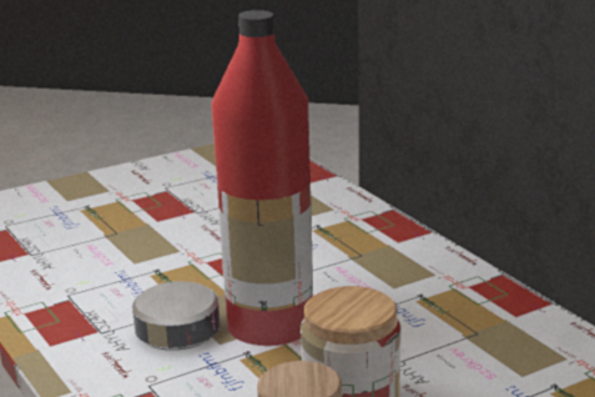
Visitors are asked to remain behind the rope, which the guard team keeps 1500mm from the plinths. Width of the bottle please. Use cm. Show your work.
Depth: about 100.0 cm
Edges: (217, 181), (309, 175)
Span in pixels = sqrt((309 - 217)^2 + (181 - 175)^2) = 92 px
Focal length: about 1090 px
Physical span = depth * span in pixels / focal length = 100.0 * 92 / 1090 = 8.4 cm
